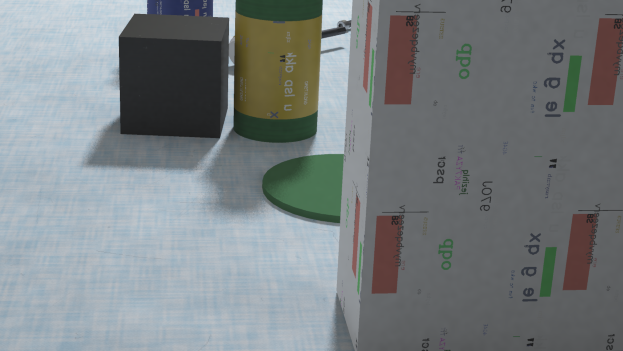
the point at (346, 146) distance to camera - 47.6 centimeters
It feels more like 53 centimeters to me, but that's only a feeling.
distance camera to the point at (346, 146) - 47.6 centimeters
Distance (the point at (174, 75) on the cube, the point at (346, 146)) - 22.9 centimeters
